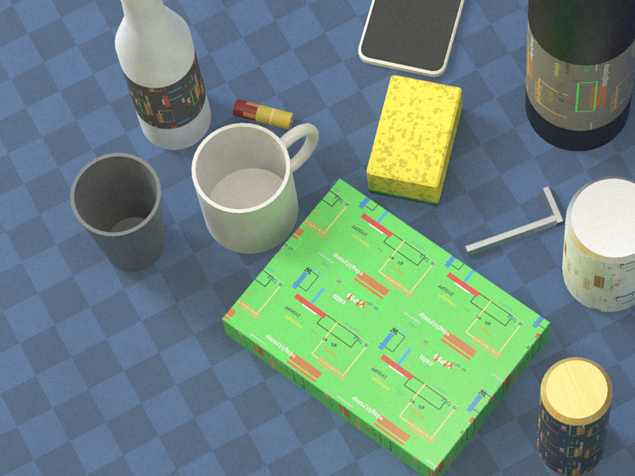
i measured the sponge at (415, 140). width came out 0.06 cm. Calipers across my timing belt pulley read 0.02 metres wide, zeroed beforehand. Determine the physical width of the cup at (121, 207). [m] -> 0.07 metres
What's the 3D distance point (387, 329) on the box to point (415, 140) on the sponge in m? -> 0.16 metres
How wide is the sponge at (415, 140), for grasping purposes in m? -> It looks closer to 0.06 metres, so I'd double-check that 0.06 cm.
